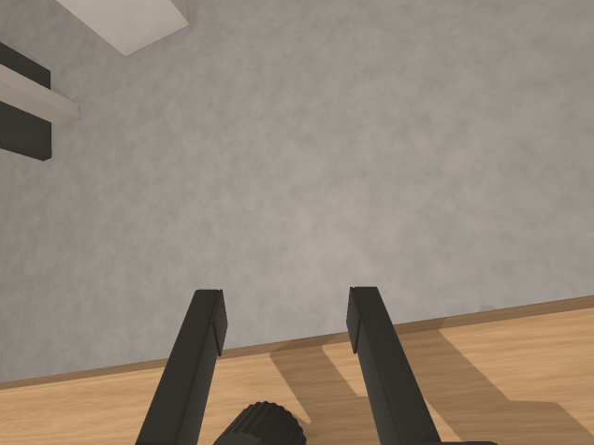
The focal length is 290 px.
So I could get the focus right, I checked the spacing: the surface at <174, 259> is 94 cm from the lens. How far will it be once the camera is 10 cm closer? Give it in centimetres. 84 cm.
